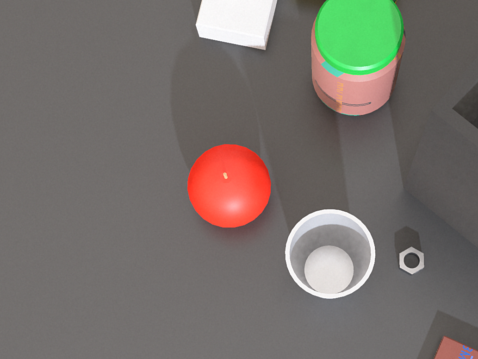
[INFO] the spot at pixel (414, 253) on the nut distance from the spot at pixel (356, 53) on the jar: 0.174 m
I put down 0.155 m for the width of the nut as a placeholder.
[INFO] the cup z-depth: 0.85 m
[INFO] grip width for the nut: 0.022 m
